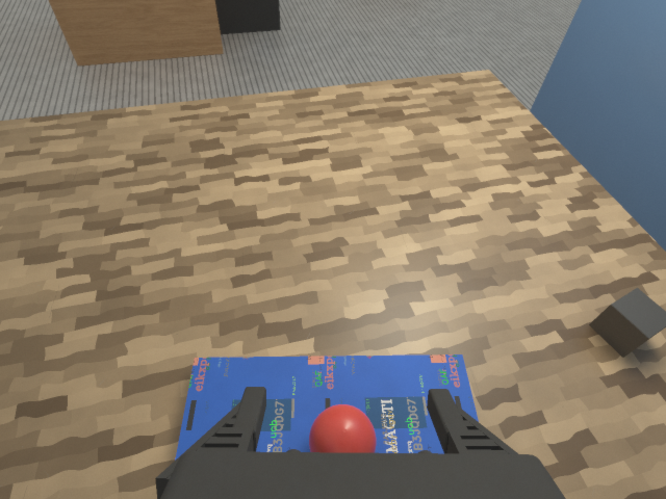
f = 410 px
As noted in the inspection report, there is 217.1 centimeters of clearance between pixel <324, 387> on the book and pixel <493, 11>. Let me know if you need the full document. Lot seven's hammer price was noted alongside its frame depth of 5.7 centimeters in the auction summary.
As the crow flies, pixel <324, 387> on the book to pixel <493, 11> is 217.1 centimeters.
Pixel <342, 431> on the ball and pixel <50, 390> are 18.9 centimeters apart.
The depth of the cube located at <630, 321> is 27.5 centimeters.
